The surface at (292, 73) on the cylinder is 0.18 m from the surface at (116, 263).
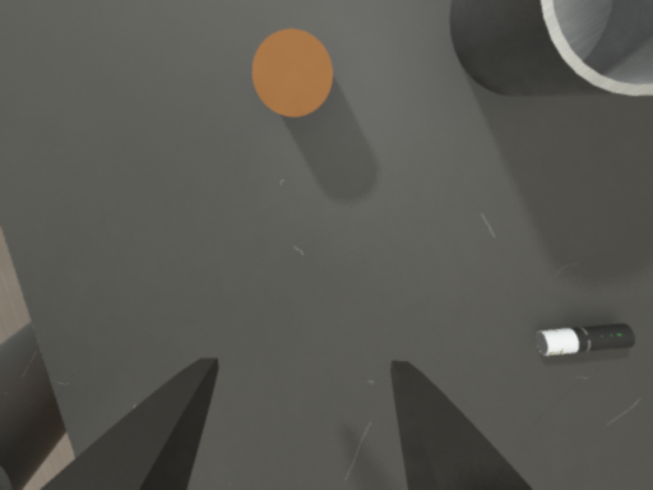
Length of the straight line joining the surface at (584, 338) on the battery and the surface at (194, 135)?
0.3 m.

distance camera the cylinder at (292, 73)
0.18 m.

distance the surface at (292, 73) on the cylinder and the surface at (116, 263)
0.18 m.

